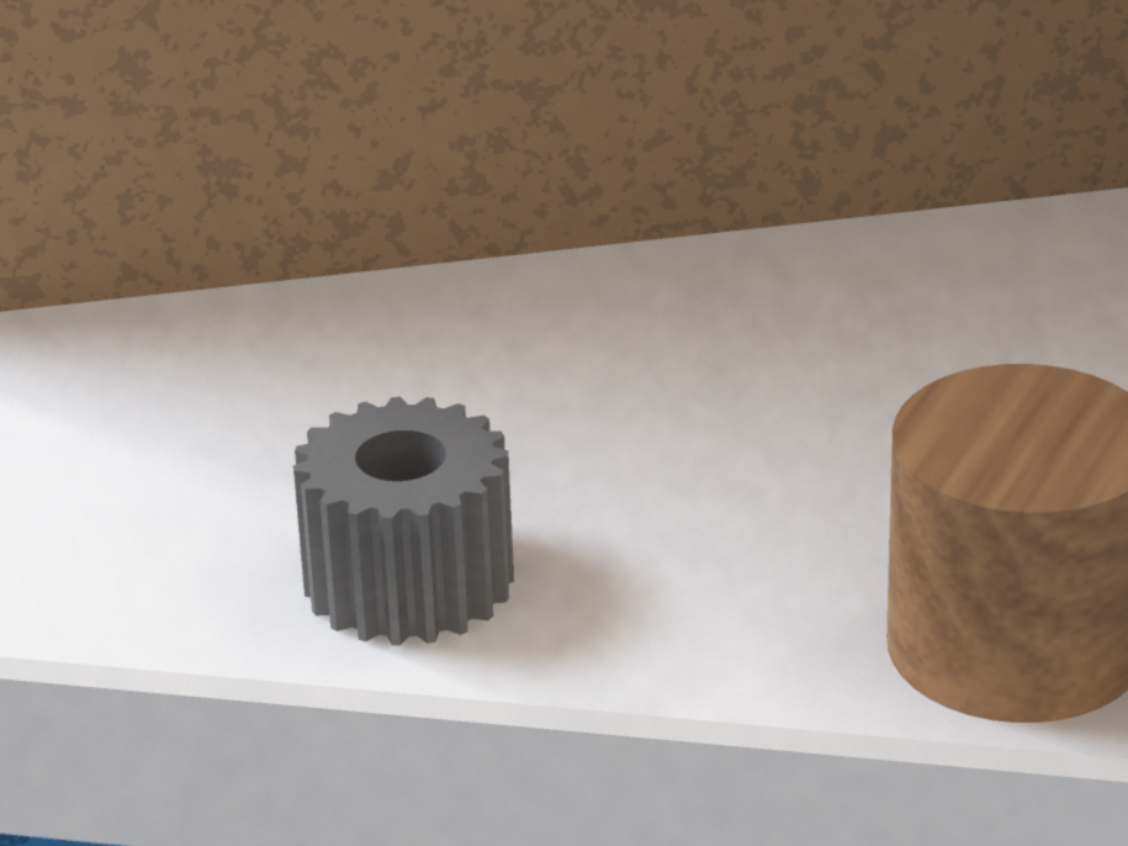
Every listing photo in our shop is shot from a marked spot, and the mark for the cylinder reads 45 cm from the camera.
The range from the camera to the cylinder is 45 cm.
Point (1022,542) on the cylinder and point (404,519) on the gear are 8 cm apart.
